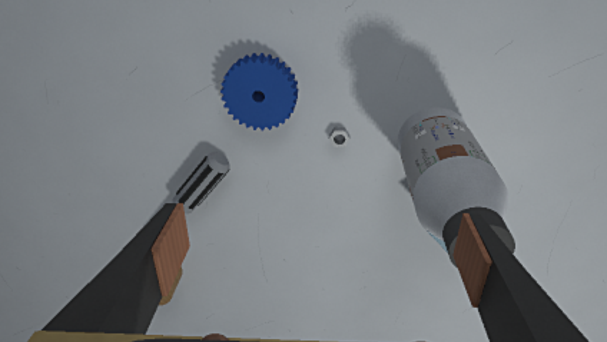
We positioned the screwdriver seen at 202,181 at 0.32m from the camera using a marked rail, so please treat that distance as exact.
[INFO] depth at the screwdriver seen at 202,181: 0.32m
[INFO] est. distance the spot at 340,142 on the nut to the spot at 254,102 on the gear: 0.07m
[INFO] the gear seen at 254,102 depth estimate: 0.28m
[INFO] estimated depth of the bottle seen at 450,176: 0.22m
